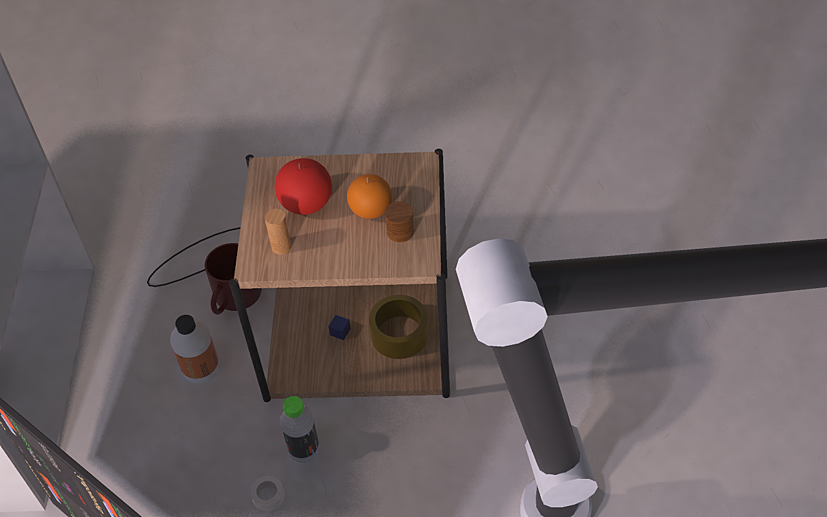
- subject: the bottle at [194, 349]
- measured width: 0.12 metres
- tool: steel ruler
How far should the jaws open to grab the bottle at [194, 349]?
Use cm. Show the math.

Actual size ≈ 12.0 cm (given)
Answer: 12.0 cm
